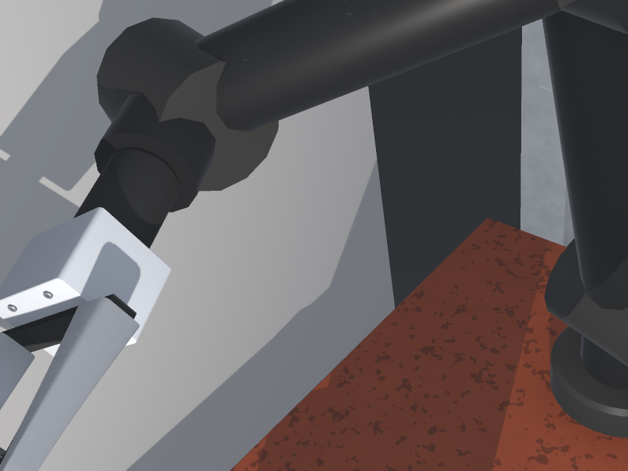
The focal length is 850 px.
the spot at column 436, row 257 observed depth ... 201cm
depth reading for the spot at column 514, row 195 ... 214.5cm
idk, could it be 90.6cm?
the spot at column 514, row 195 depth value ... 214.5cm
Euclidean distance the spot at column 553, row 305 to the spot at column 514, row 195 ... 149.9cm
